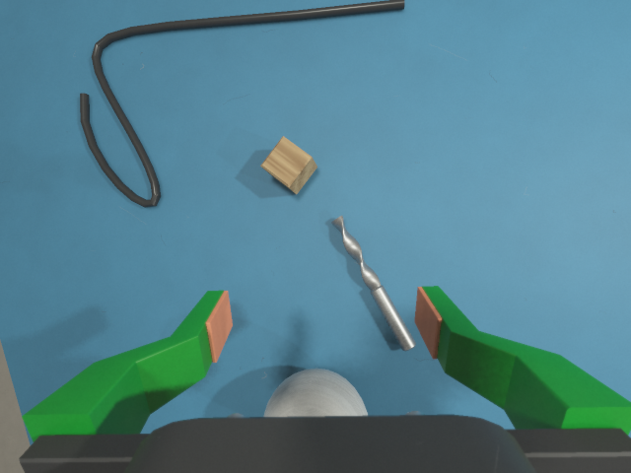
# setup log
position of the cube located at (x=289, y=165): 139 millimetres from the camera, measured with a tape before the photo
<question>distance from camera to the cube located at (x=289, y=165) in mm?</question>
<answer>139</answer>
